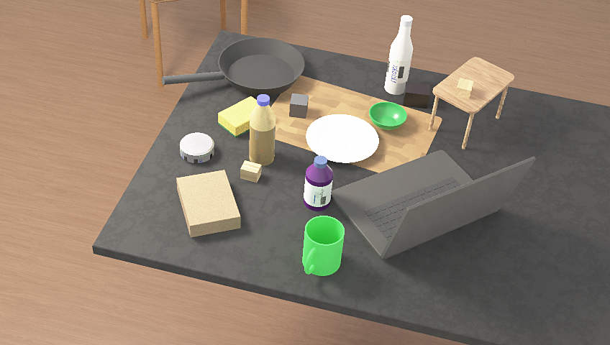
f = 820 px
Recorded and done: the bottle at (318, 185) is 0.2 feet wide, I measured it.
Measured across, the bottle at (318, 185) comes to 0.2 feet.
